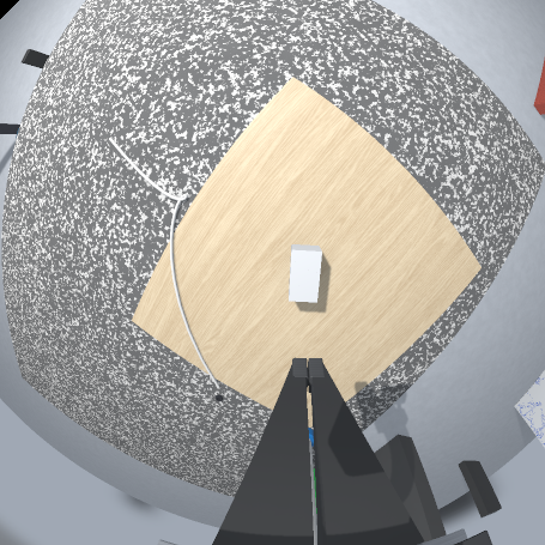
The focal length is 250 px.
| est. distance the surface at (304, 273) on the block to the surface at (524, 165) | 18.3 in |
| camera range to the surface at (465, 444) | 54.6 in |
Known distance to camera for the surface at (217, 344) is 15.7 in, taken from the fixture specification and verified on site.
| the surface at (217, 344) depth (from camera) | 15.7 in |
